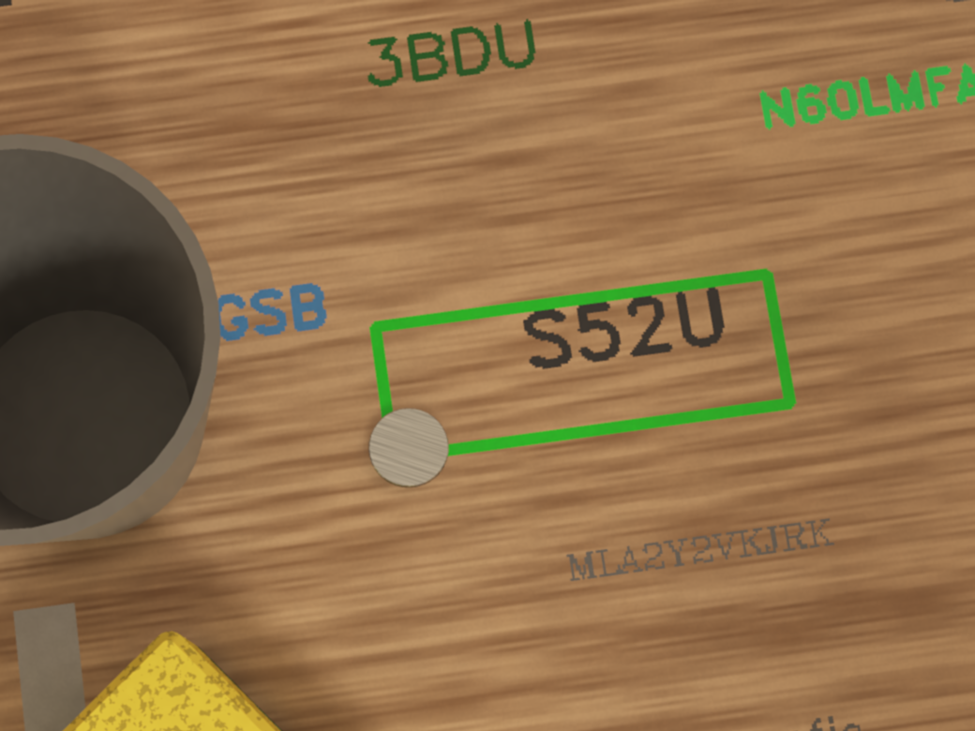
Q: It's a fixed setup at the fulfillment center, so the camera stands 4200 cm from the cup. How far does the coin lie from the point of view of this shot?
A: approximately 44.3 cm
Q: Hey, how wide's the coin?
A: approximately 1.8 cm
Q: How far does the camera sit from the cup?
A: Roughly 44.6 cm. The 4200 cm figure must have the wrong number or unit.
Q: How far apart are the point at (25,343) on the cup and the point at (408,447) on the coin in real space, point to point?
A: approximately 9.3 cm
